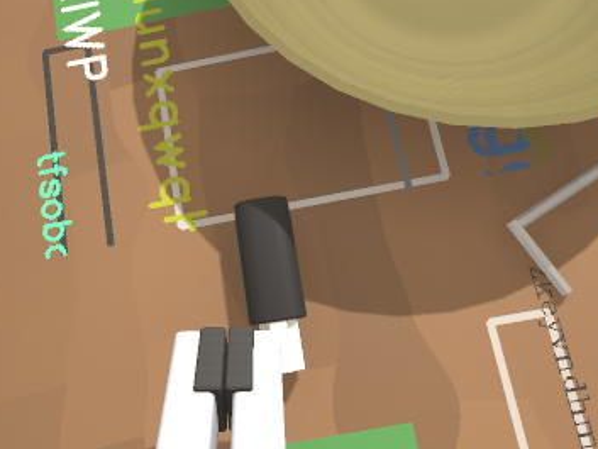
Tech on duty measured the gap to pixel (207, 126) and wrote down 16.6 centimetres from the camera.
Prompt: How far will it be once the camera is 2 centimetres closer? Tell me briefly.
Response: Going by the figure you gave, it's 14.6 centimetres.

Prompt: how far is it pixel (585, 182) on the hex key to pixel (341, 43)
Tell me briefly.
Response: It comes to 9 centimetres.

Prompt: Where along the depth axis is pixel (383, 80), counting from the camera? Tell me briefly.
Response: The depth is 15 centimetres.

